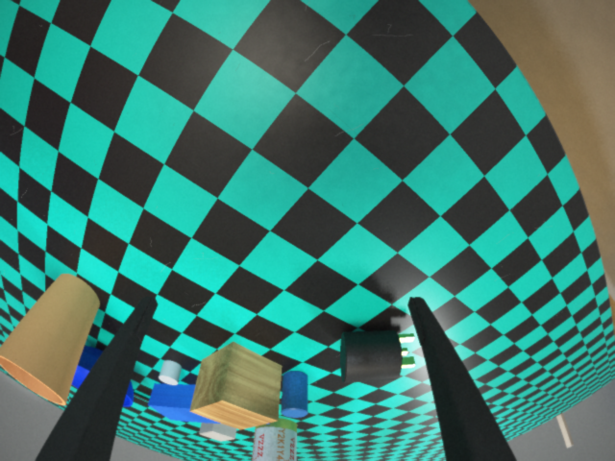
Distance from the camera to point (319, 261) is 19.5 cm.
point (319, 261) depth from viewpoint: 19.5 cm.
